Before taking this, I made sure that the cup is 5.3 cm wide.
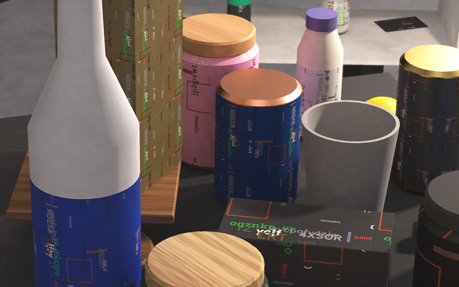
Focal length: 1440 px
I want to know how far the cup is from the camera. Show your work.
Physical size = 5.3 cm (your figure)
Edges: (303, 150), (392, 158)
Apparent size = √((392 - 303)² + (158 - 150)²) = 89 px
Depth = focal length × physical size / apparent size = 1440 × 5.3 / 89 = 85.8 cm
